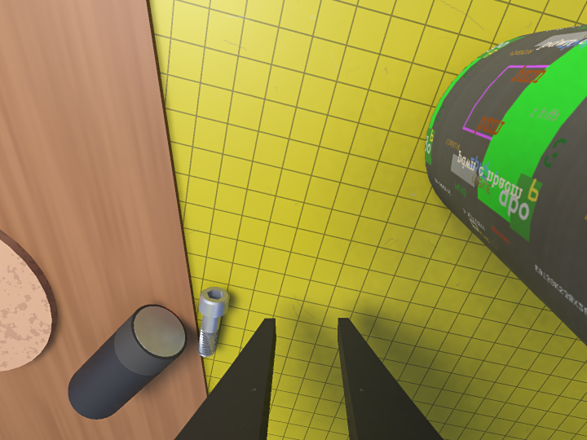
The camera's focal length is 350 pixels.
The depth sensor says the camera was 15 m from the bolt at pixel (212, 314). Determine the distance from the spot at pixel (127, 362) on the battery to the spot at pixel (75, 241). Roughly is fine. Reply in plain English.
It's about 5 centimeters.
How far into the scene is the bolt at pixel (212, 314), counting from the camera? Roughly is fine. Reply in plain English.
I think there's been a mix-up: it looks like 15 centimeters, not 15 m.
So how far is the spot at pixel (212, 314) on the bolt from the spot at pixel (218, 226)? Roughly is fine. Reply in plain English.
Looks like 4 centimeters.
